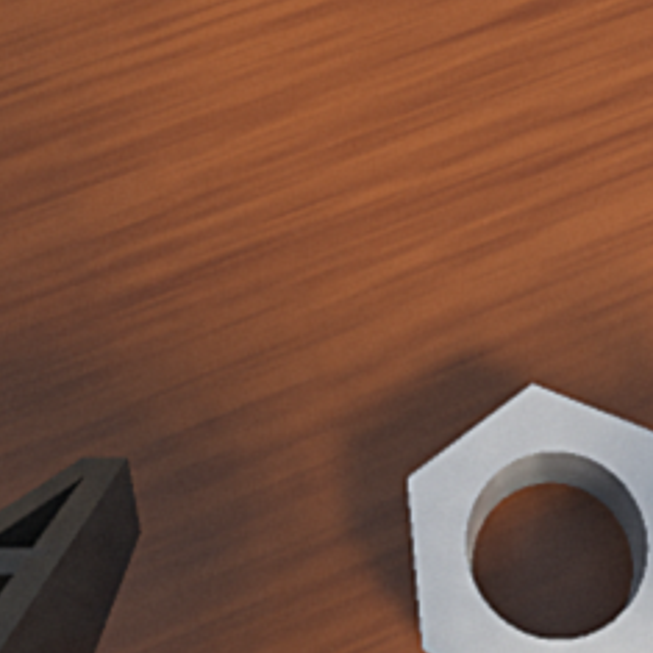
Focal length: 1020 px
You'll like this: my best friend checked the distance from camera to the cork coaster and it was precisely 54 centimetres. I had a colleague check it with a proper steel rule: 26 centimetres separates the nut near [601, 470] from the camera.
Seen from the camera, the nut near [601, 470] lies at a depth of 26 centimetres.
